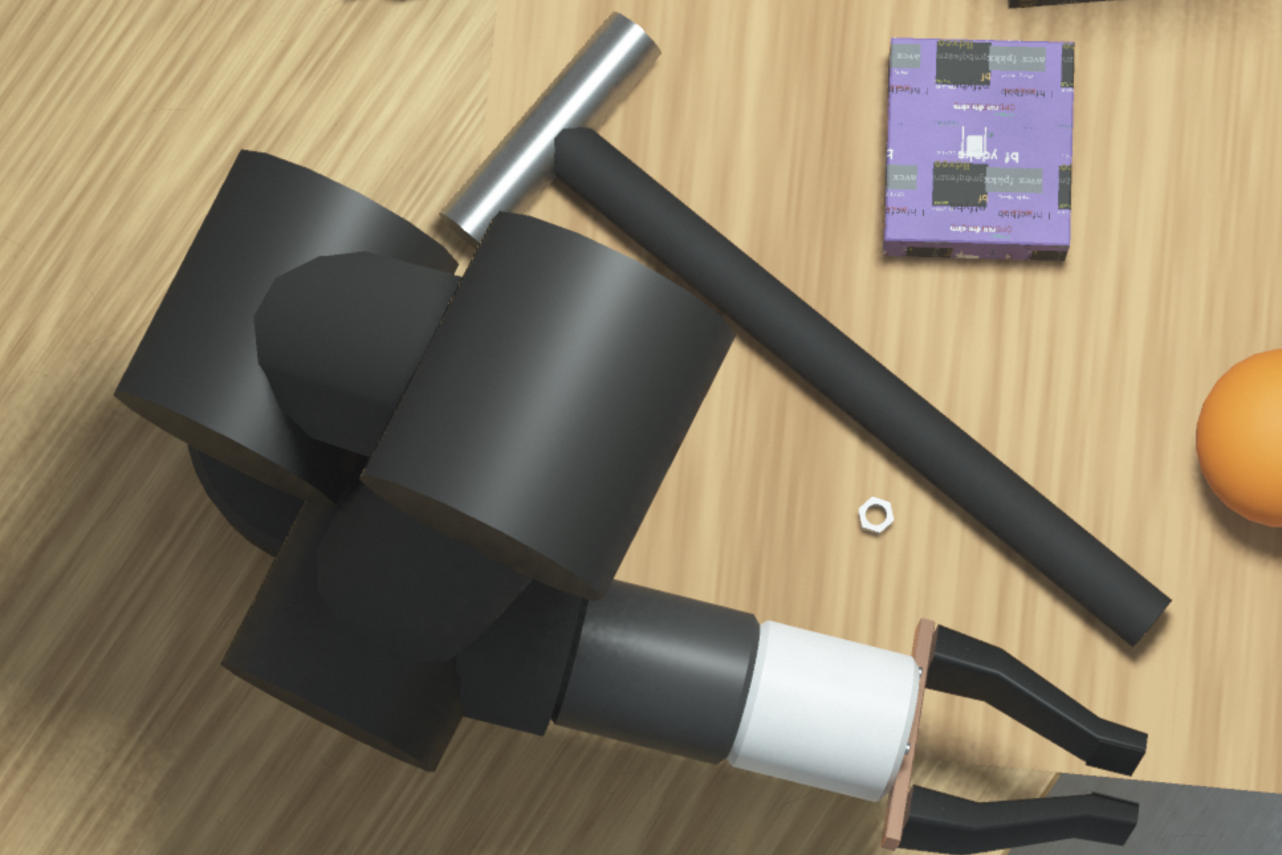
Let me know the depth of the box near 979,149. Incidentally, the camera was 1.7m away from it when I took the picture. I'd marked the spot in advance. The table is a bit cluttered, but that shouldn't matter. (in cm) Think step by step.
Depth = 170.0 cm, as given
There's nothing to calculate: the depth is 170.0 cm.
